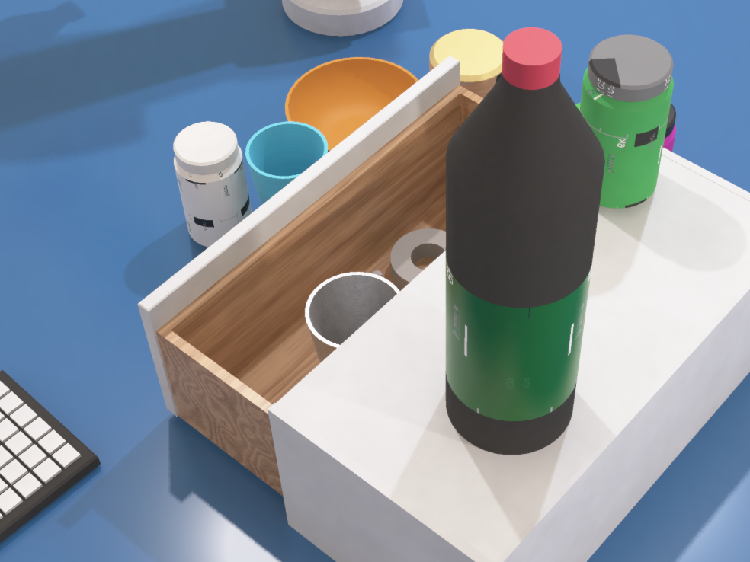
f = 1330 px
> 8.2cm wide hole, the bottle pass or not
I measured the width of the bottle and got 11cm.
No
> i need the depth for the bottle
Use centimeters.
95.4
